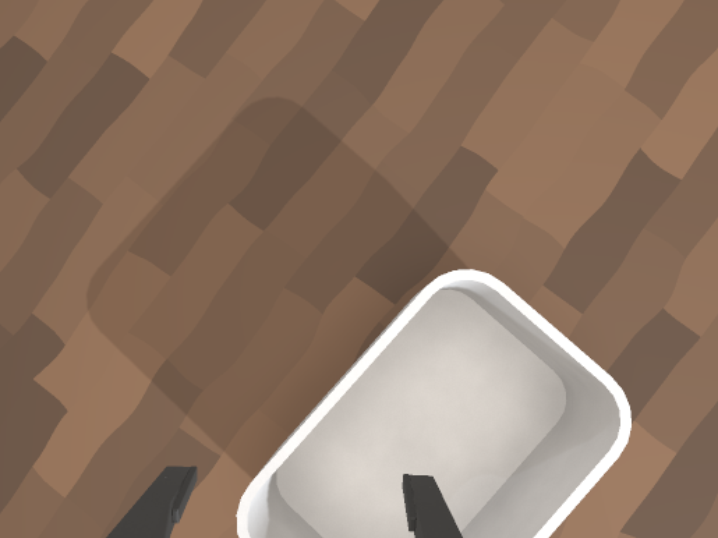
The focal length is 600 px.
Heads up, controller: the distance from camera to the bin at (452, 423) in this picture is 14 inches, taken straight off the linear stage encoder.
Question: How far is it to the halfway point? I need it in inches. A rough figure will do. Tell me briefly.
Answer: That comes to 7 inches.

